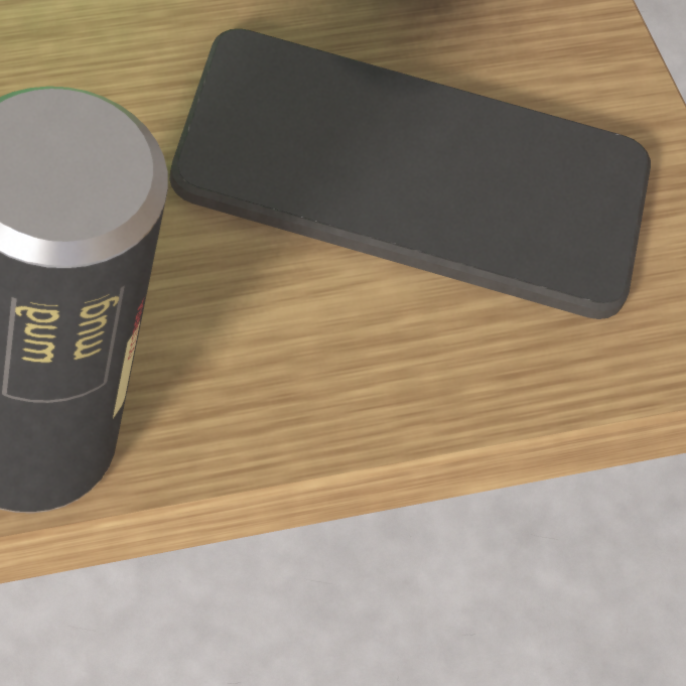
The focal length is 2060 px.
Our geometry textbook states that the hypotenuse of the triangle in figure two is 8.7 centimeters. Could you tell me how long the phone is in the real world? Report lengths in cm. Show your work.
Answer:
Depth ≈ 65.6 cm
Opposite edges: (191, 106), (638, 235)
Size in the image = √((638 − 191)² + (235 − 106)²) = 465 px
Actual size = depth × size in the image ÷ focal length = 65.6 × 465 ÷ 2060 = 14.8 cm
